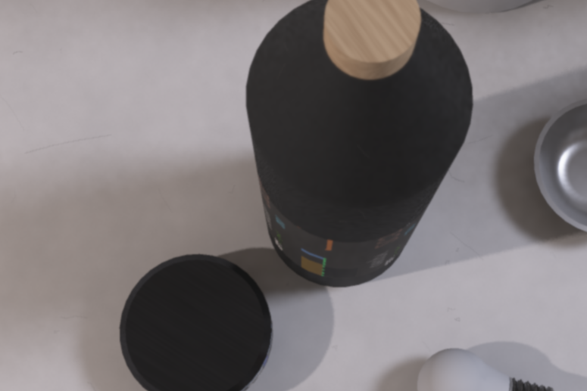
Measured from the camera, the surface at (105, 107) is 64 cm away.
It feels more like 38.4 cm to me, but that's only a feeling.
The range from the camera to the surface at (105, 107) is 64 cm.
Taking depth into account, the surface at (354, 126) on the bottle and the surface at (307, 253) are 17.4 cm apart.
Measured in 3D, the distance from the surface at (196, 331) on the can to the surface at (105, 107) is 15.8 cm.
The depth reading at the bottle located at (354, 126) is 35.5 cm.
